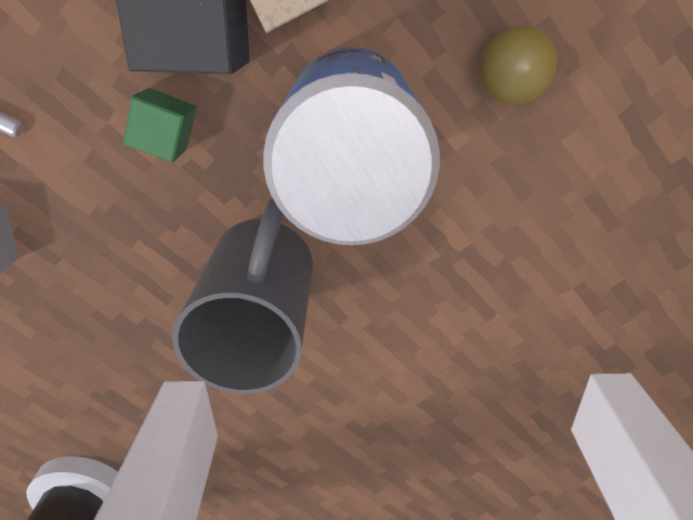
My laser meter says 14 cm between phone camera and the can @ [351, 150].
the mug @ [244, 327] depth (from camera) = 24 cm
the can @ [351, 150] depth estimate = 14 cm
